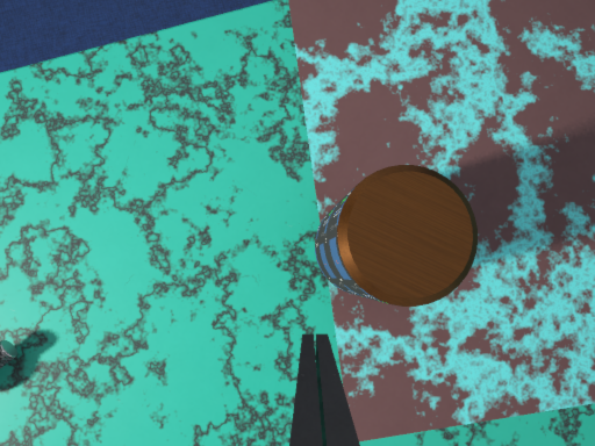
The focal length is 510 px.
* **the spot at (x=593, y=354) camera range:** 35.5 cm
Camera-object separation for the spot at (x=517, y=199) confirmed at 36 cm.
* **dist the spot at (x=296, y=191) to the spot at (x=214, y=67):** 10.5 cm
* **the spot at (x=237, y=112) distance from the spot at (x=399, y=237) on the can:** 17.5 cm
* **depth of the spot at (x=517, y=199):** 36 cm
